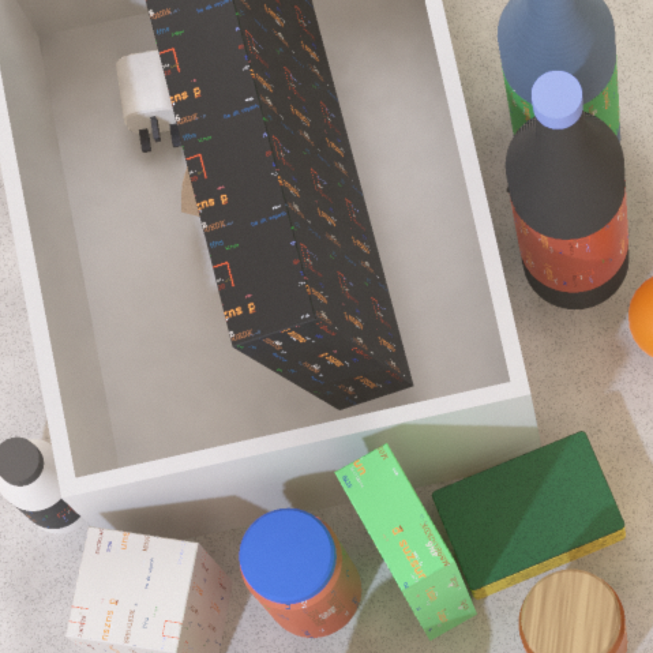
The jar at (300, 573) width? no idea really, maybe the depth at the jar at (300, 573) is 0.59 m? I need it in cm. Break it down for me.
Distance from the camera ≈ 157.6 cm
Edge pixels: (258, 600), (341, 545)
Apparent span = √((341 − 258)² + (600 − 545)²) = 100 px
Focal length ≈ 2470 px
True span = distance from the camera × apparent span / focal length = 157.6 × 100 / 2470 = 6.4 cm
